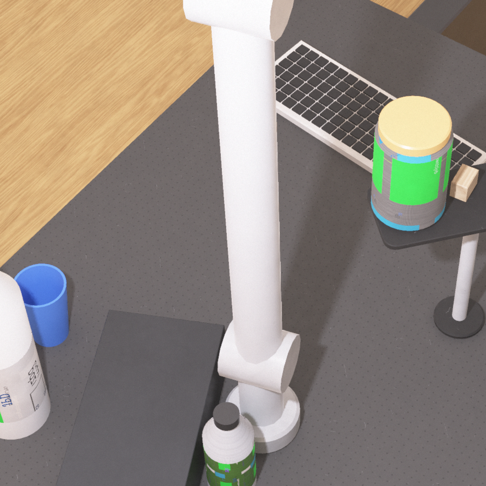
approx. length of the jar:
0.16 meters
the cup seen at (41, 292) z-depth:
1.84 meters
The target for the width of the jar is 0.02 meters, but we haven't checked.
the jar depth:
1.55 meters
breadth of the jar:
0.08 meters
